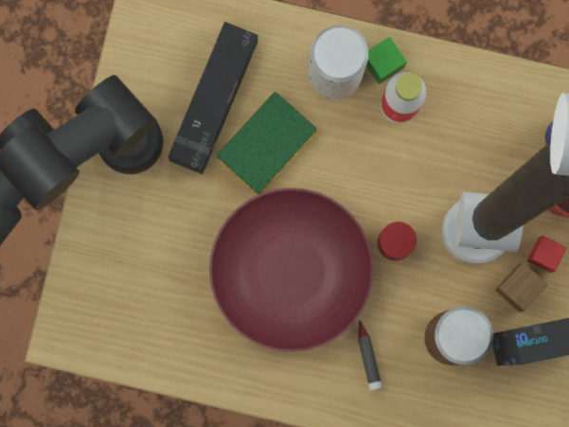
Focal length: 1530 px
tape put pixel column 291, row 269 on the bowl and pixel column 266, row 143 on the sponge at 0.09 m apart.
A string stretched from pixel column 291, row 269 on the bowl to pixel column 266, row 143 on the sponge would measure 0.09 m.
